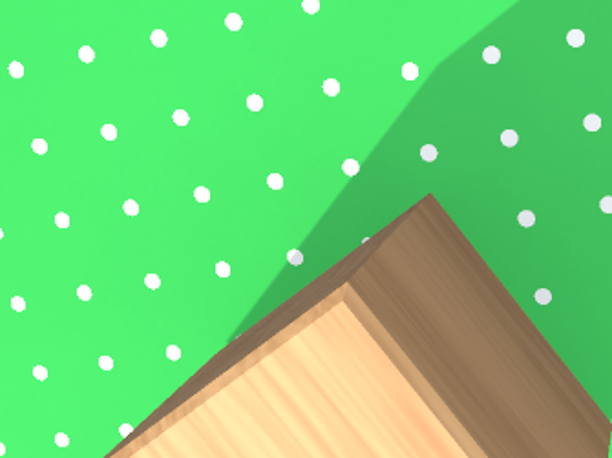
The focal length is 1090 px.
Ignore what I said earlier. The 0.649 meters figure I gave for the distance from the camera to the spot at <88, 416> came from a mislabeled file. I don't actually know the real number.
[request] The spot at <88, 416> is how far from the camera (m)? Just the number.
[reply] 0.192
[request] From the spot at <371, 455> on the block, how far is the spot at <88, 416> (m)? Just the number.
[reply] 0.08
